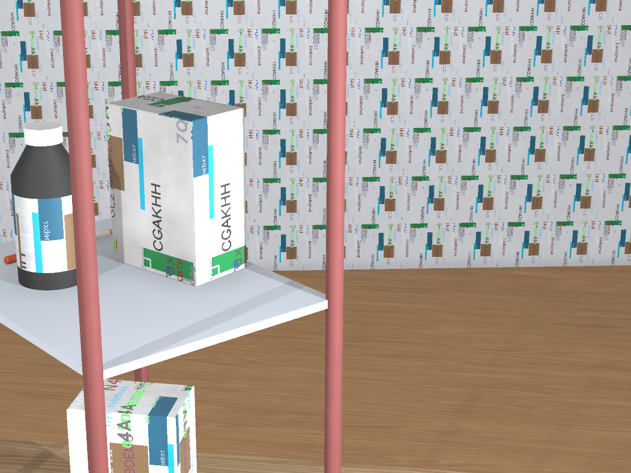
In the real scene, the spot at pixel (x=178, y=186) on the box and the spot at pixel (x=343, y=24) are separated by 0.191 meters, point to point.
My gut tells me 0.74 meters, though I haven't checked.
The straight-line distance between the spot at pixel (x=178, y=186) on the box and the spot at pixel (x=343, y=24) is 0.191 meters.
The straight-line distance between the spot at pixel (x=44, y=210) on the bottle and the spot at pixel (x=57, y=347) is 0.135 meters.
